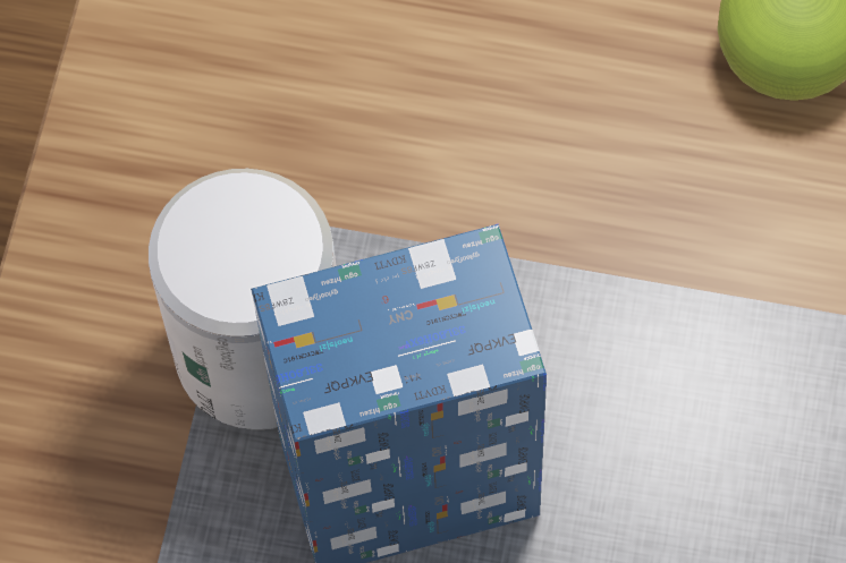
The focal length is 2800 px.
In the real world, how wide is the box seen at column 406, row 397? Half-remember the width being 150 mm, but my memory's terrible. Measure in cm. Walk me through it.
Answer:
Depth ≈ 105.1 cm
Edge pixels: (279, 433), (542, 362)
Size in the image = sqrt((542 - 279)^2 + (433 - 362)^2) = 272 px
Physical size = depth * size in the image / focal length = 105.1 * 272 / 2800 = 10.2 cm
